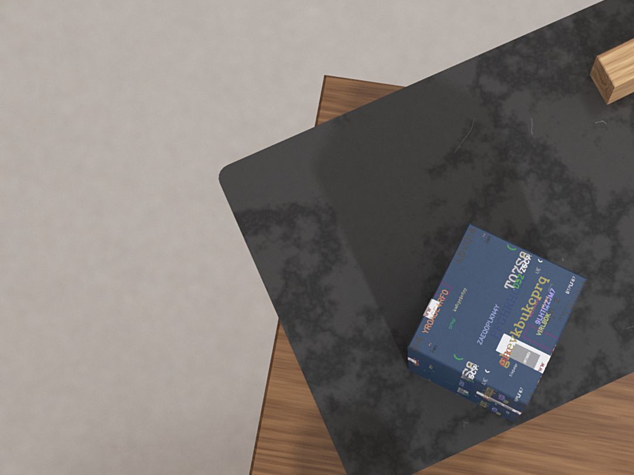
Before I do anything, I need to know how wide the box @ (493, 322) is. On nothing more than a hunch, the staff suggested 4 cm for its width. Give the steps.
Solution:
Depth ≈ 67.5 cm
Opposite edges: (434, 293), (552, 351)
Span in the image = √((552 − 434)² + (351 − 293)²) = 131 px
Focal length ≈ 1240 px
Physical span = depth × span in the image / focal length = 67.5 × 131 / 1240 = 7.1 cm
